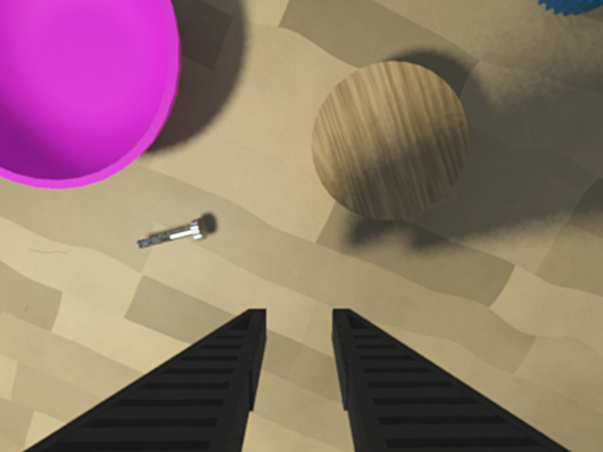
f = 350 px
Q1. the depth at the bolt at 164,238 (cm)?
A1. 14.6 centimetres

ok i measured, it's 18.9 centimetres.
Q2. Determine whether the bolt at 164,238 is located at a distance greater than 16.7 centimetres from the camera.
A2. yes

